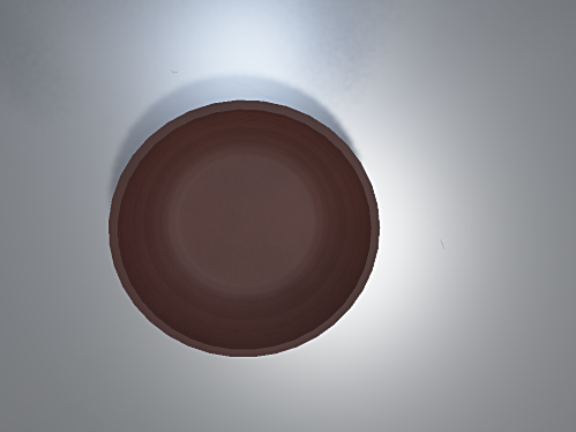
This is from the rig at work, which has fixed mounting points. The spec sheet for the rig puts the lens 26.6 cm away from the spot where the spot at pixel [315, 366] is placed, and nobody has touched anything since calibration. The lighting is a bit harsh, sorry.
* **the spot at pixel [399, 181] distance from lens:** 24.6 cm
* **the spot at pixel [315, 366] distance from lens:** 26.6 cm
